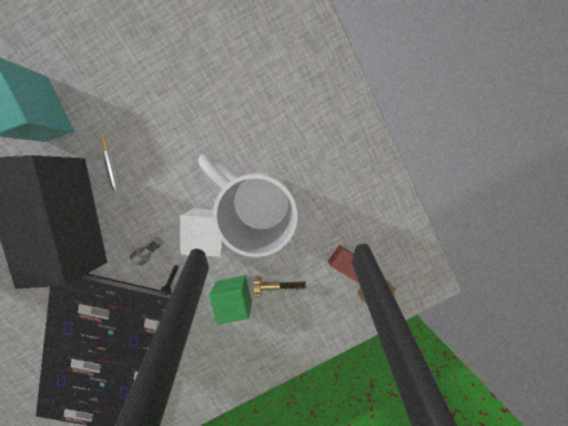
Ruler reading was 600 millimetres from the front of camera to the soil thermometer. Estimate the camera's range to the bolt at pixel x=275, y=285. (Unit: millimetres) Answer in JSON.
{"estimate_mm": 265}

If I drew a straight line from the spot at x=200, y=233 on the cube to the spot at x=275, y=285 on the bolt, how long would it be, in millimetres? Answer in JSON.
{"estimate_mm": 104}

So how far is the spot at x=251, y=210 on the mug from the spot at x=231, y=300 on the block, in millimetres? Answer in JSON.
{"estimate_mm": 98}

